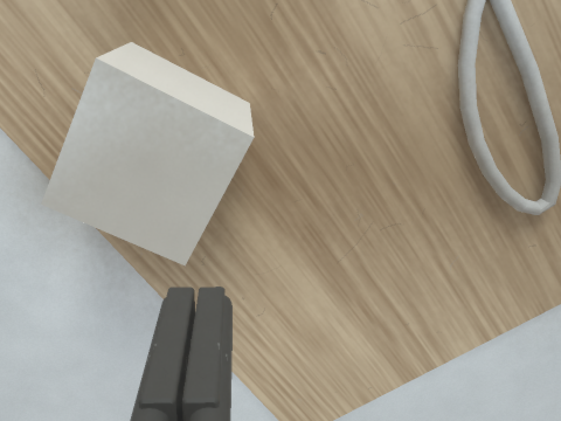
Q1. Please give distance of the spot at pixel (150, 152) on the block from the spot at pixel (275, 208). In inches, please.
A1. 2.7

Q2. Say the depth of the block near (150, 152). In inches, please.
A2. 5

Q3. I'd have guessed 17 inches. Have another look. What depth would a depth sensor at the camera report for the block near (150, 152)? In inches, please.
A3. 5

